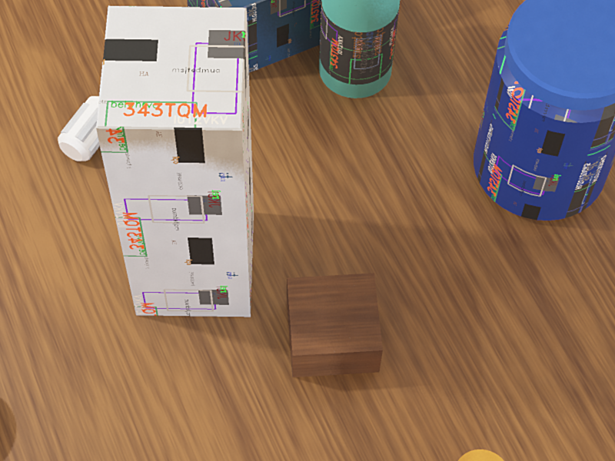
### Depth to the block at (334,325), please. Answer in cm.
76.5 cm

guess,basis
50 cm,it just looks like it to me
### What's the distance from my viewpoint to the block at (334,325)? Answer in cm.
76.5 cm

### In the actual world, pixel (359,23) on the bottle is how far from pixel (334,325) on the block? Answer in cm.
18.5 cm

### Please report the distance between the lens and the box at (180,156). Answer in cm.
64.8 cm

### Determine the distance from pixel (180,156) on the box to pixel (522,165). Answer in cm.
23.2 cm

